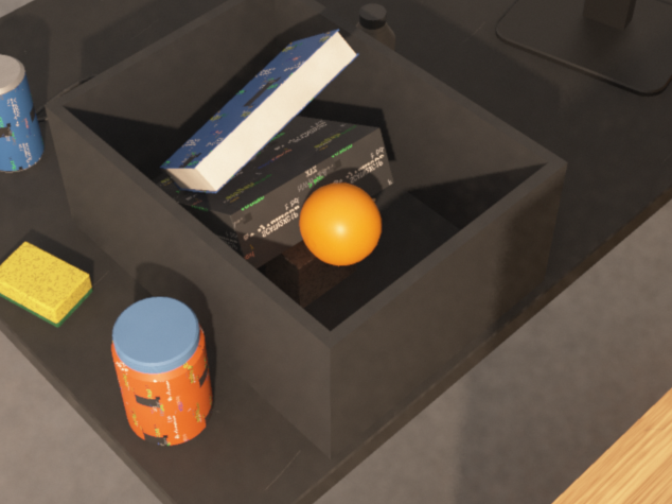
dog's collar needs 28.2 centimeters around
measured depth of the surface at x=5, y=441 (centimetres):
210.1
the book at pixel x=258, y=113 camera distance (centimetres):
104.9
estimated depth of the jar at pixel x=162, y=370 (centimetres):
100.4
